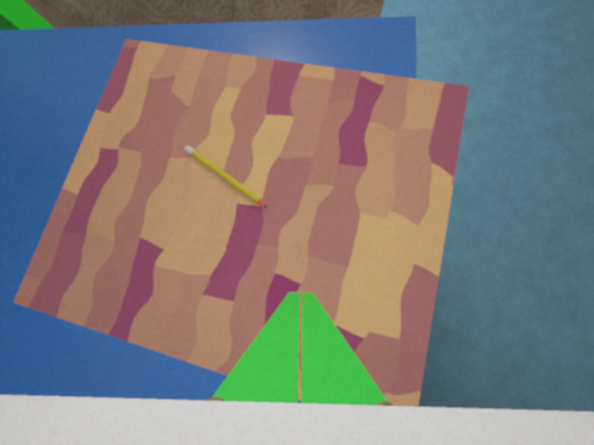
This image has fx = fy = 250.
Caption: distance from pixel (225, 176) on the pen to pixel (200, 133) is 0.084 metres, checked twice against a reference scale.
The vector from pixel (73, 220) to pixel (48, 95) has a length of 0.219 metres.
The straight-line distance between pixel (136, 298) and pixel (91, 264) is 0.083 metres.
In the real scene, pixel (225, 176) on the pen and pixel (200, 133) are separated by 0.084 metres, point to point.
